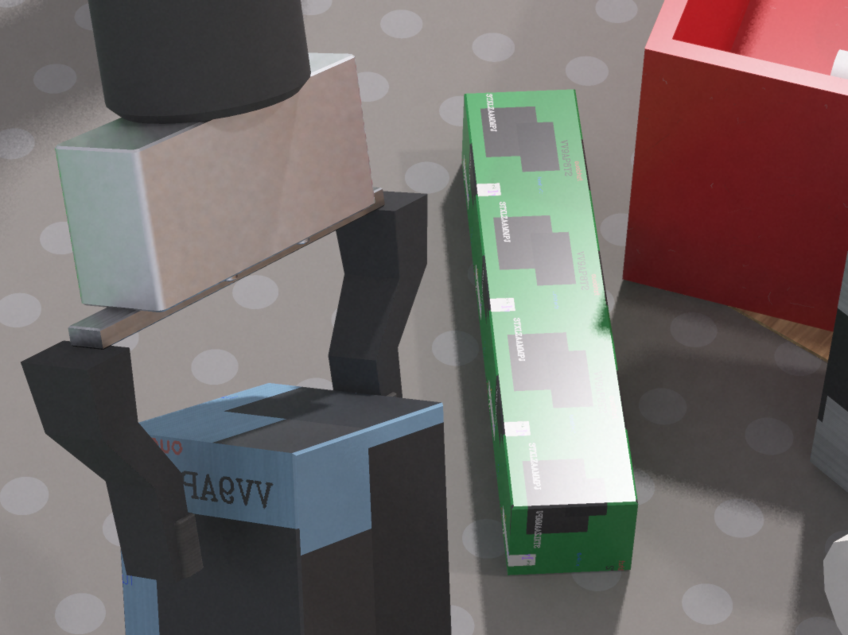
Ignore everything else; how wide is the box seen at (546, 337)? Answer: about 0.049 m
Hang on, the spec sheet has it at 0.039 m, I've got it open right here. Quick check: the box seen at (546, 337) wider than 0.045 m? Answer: no
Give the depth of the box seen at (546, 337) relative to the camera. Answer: about 0.838 m
